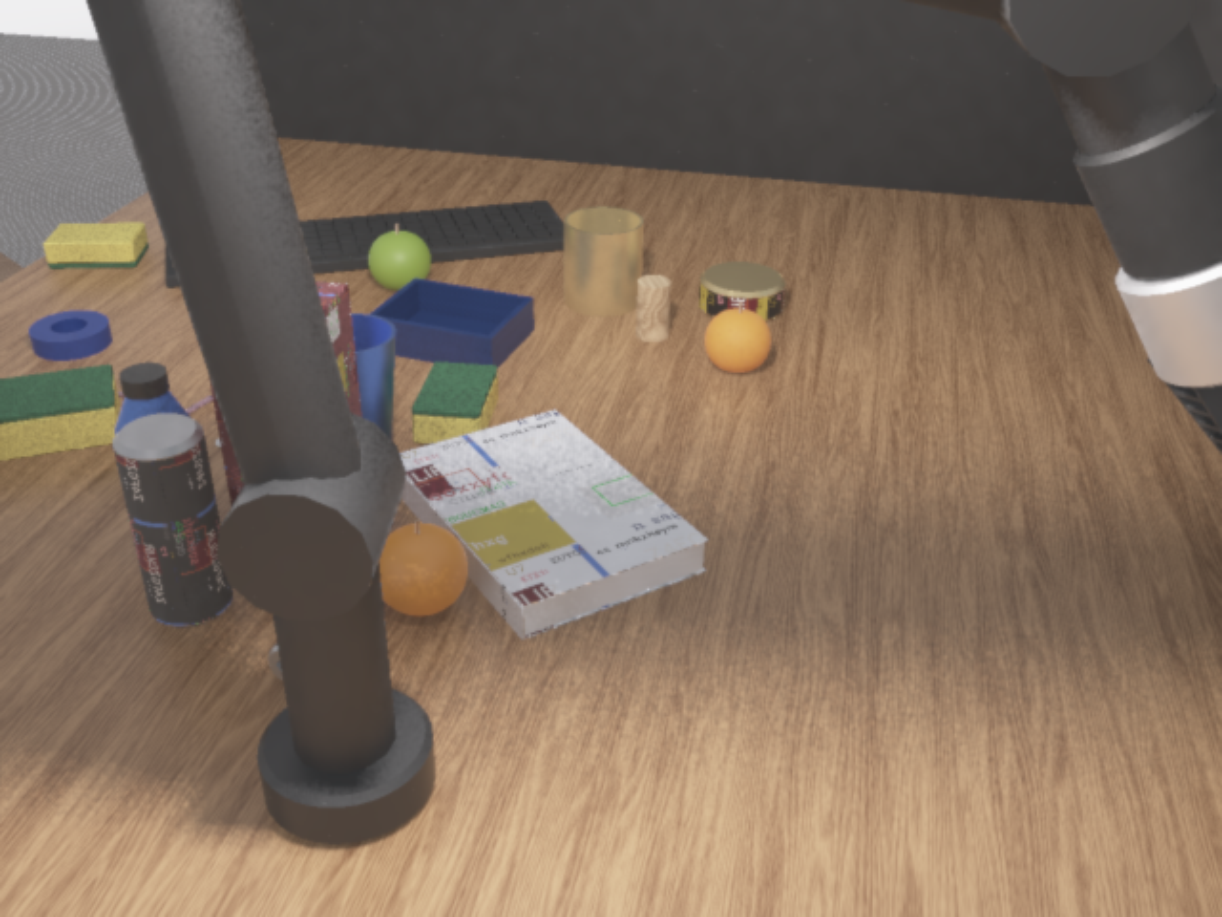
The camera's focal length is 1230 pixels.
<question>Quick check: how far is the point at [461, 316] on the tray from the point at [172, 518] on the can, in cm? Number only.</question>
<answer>49.8</answer>
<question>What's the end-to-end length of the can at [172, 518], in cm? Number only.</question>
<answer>14</answer>
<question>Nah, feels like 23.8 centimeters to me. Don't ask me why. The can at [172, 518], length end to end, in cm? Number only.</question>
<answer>14</answer>
